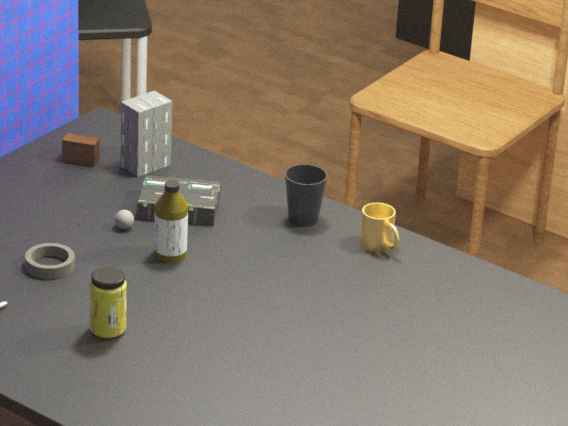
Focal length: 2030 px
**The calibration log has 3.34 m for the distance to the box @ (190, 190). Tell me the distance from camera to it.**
3.34 m

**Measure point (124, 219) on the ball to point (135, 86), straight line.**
About 1.65 m

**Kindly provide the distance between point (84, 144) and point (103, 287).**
About 0.54 m

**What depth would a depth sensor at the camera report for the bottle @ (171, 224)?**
About 3.17 m

